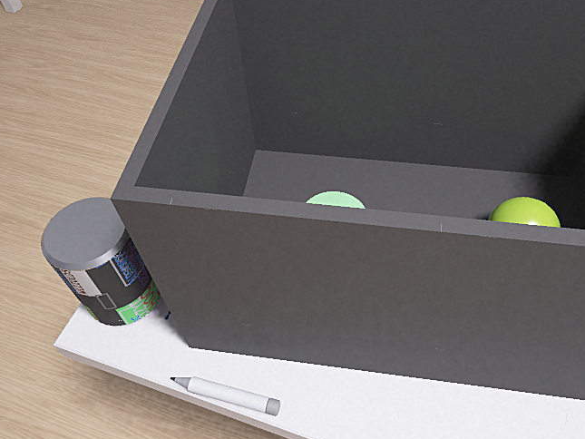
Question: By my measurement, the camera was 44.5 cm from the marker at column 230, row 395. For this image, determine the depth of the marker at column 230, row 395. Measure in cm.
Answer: 44.5 cm

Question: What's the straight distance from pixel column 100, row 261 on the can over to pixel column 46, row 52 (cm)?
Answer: 177 cm

